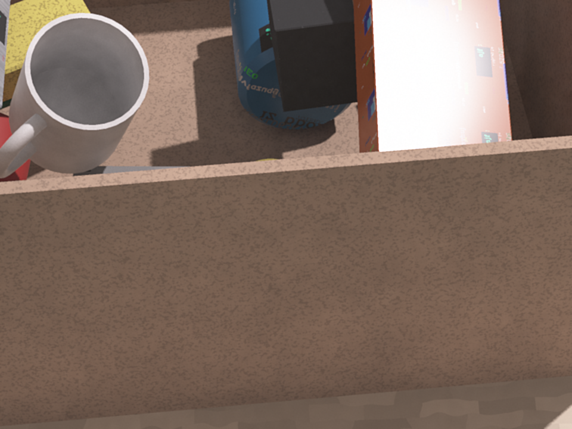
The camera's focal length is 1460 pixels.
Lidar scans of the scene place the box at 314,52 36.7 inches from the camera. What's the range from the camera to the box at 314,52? Seen from the camera, the box at 314,52 lies at a depth of 36.7 inches.
